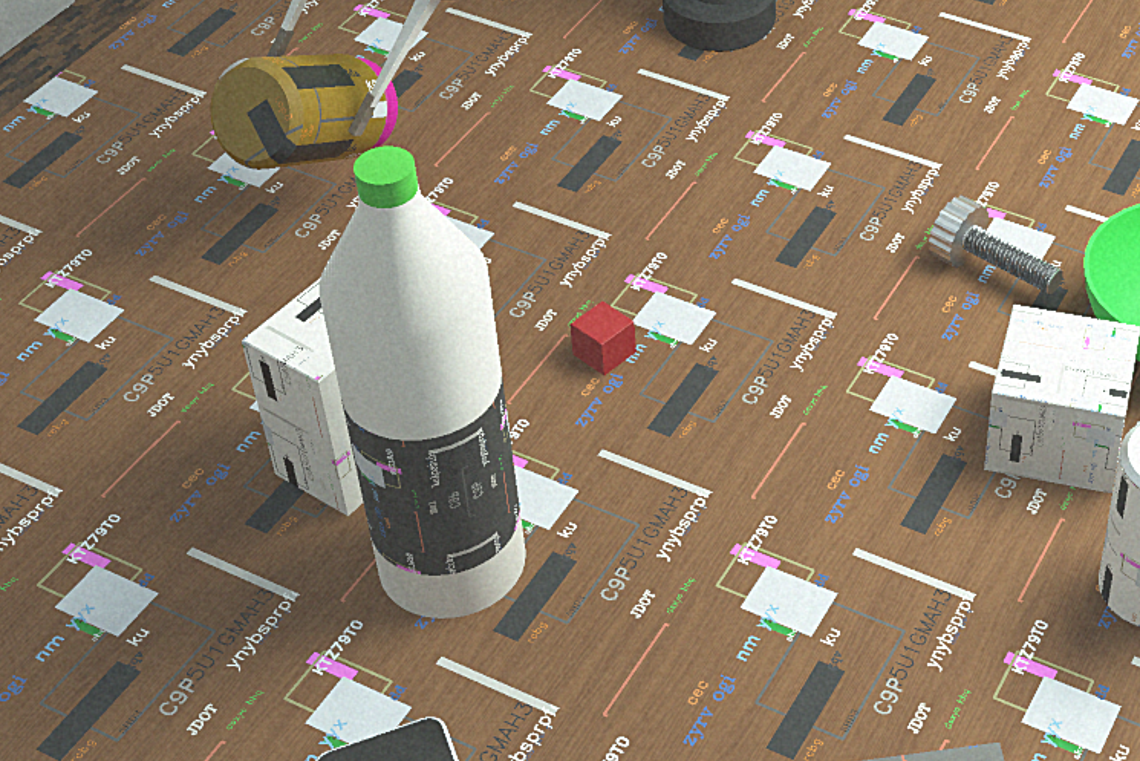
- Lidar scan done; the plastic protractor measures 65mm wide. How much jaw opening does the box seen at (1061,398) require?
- 82mm
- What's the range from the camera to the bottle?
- 1056mm
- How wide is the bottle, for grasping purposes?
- 85mm
